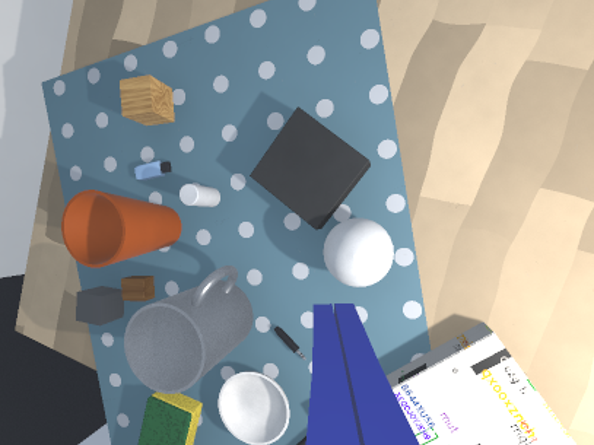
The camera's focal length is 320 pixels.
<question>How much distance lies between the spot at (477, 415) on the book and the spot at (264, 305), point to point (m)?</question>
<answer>Around 0.236 meters, point to point.</answer>
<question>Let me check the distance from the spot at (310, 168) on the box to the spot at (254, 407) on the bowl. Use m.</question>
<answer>The distance is about 0.285 meters.</answer>
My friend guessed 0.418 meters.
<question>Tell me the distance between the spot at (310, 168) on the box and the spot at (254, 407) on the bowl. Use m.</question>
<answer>0.285 meters or so.</answer>
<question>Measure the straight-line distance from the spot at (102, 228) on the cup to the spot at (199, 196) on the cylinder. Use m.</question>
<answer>Somewhere around 0.114 meters.</answer>
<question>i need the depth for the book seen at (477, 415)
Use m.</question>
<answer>About 0.283 meters from the camera.</answer>
